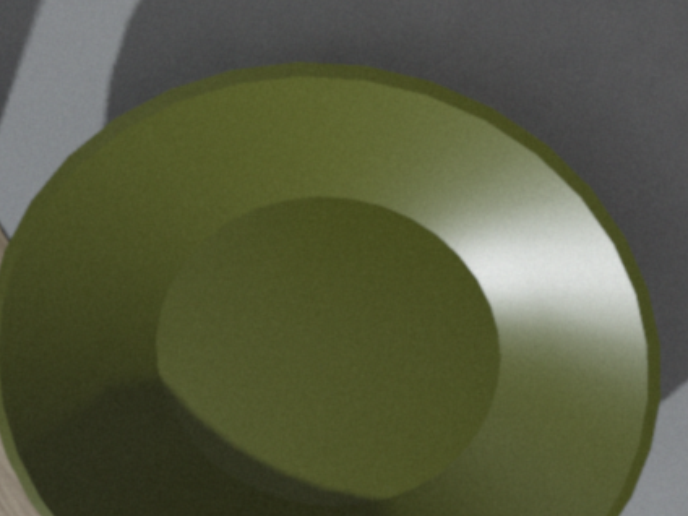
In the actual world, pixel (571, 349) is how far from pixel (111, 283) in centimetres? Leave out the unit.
11.2
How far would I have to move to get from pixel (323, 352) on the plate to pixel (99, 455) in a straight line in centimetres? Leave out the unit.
6.3
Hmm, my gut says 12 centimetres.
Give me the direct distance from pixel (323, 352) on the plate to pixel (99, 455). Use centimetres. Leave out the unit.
6.3
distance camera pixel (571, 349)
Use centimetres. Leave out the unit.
19.8
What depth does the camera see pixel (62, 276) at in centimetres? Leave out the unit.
19.6
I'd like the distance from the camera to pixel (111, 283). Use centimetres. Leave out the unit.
20.3
